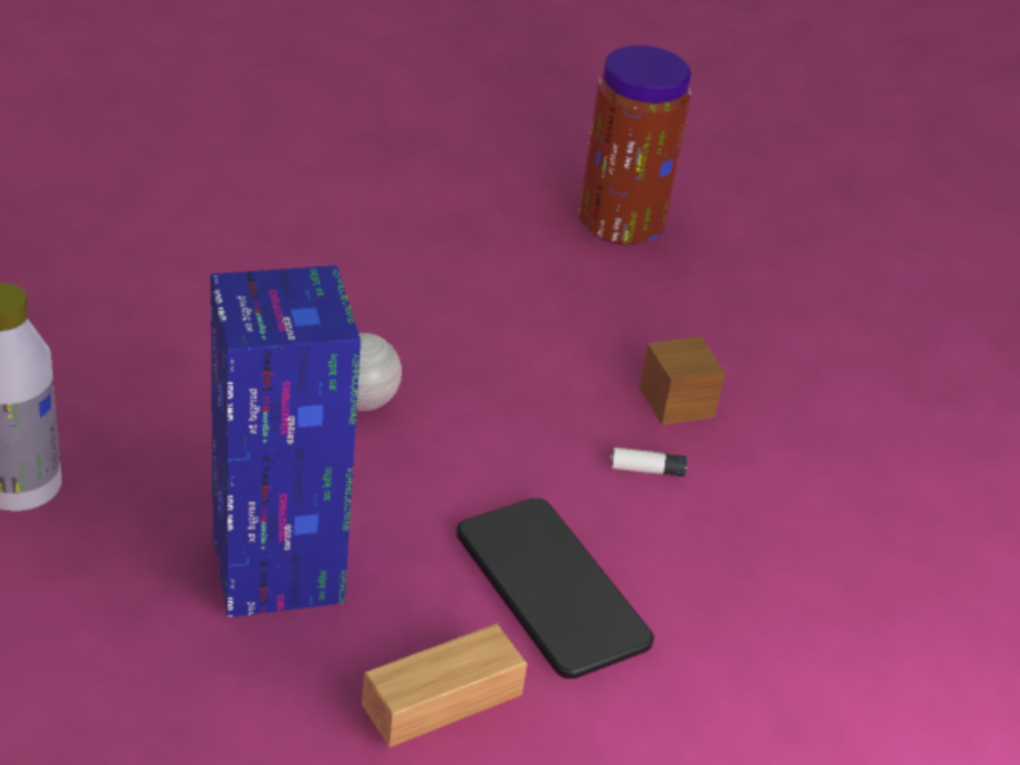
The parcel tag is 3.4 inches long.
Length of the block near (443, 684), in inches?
3.6 inches.
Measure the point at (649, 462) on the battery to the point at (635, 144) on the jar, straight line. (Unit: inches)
11.1 inches.
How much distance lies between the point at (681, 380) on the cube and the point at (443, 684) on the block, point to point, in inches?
12.6 inches.
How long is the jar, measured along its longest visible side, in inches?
6.1 inches.
